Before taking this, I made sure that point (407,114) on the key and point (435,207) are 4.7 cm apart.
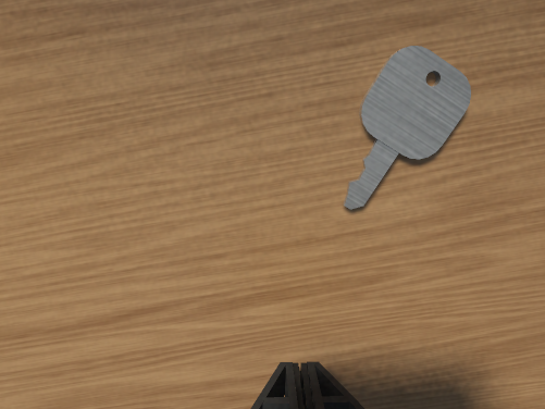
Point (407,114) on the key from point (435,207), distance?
4.7 cm

